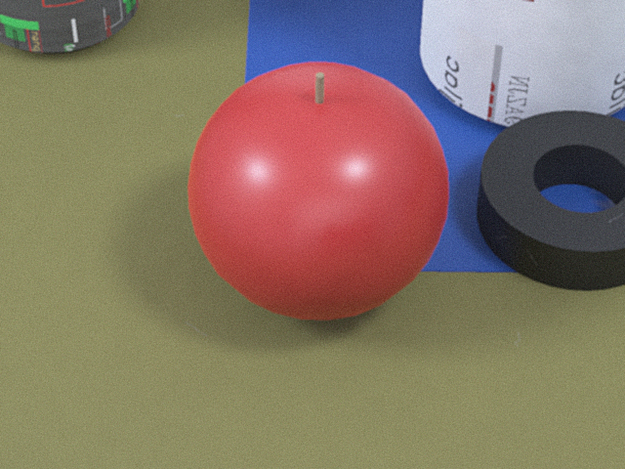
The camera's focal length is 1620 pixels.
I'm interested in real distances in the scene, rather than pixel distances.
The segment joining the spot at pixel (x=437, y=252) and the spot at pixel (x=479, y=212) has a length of 20 millimetres.
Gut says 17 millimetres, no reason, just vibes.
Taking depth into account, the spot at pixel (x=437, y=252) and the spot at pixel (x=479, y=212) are 20 millimetres apart.
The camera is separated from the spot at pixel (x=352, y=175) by 466 millimetres.
